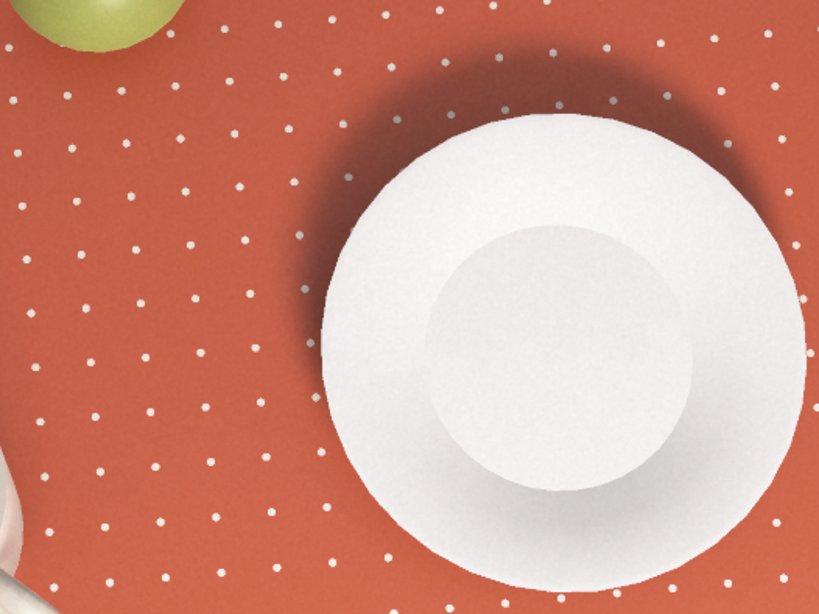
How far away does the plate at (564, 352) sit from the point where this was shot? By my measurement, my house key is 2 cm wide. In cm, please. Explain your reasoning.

Real size ≈ 16.1 cm
Edge pixels: (333, 275), (795, 430)
Size in pixels = sqrt((795 - 333)^2 + (430 - 275)^2) = 487 px
Focal length ≈ 3110 px
Depth = focal length * real size / size in pixels = 3110 * 16.1 / 487 = 102.8 cm
